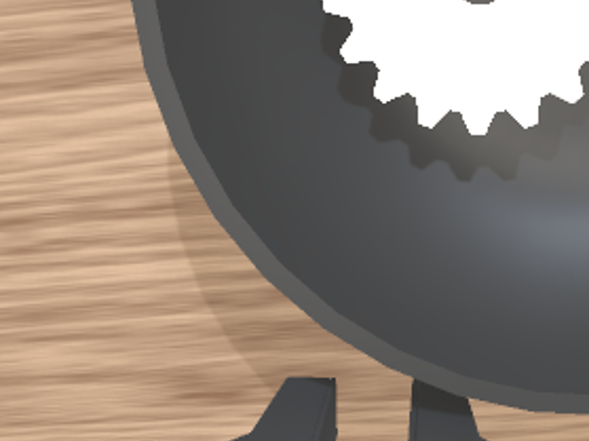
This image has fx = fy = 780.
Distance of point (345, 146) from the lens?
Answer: Roughly 4.7 inches.
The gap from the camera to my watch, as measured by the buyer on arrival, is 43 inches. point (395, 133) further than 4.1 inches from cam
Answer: Yes.
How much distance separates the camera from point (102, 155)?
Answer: Roughly 5.5 inches.
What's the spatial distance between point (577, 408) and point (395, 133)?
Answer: Roughly 1.9 inches.
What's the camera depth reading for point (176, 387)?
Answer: Roughly 5.8 inches.
